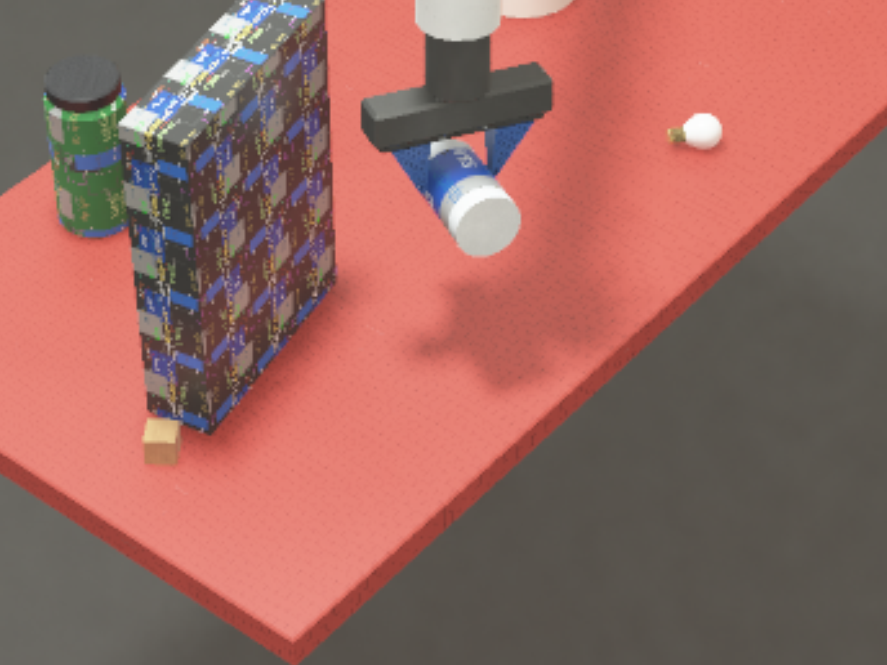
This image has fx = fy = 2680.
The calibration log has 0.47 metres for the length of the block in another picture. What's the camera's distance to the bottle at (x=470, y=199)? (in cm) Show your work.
True span ~ 9.5 cm
Opposite edges: (430, 150), (503, 247)
Span in the image = sqrt((503 - 430)**2 + (247 - 150)**2) = 121 px
Distance from the camera = focal length * true span / span in the image = 2680 * 9.5 / 121 = 210.4 cm
